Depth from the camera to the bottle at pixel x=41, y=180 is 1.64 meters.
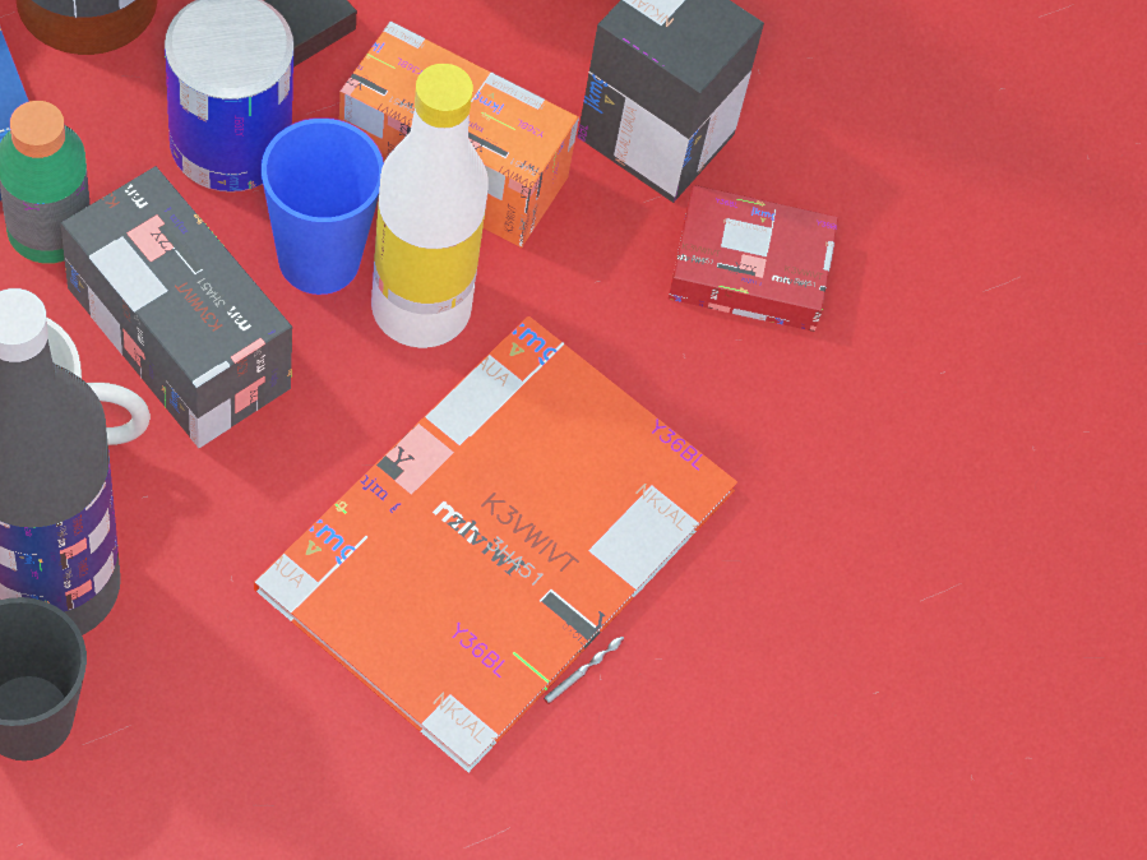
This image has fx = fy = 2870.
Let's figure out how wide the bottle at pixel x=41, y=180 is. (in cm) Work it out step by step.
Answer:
Distance ≈ 164.0 cm (given)
Opposite edges: (0, 186), (87, 177)
Apparent size = √((87 - 0)² + (186 - 177)²) = 87 px
Physical size = distance × apparent size / focal length = 164.0 × 87 / 2870 = 5.0 cm
